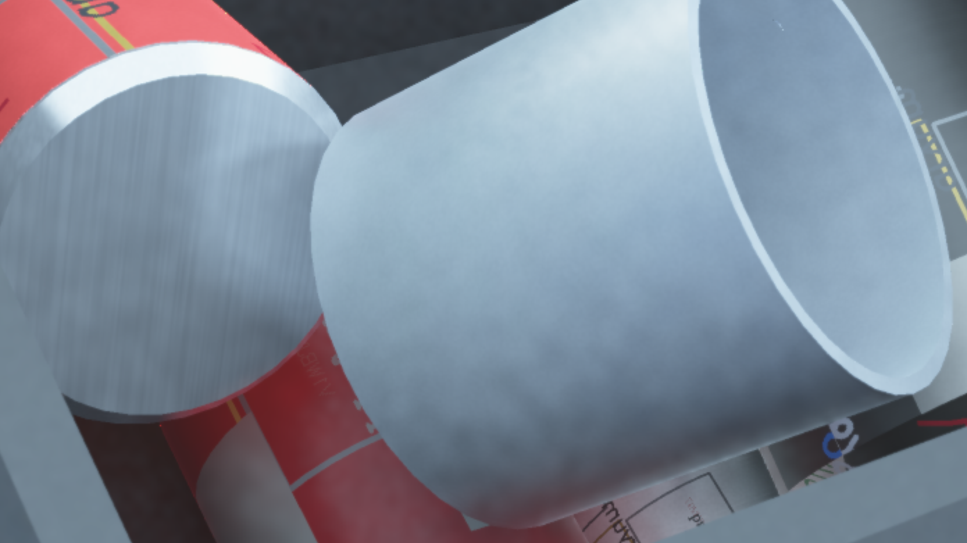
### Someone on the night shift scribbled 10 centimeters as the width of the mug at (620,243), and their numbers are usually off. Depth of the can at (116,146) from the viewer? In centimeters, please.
35

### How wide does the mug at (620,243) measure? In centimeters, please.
8

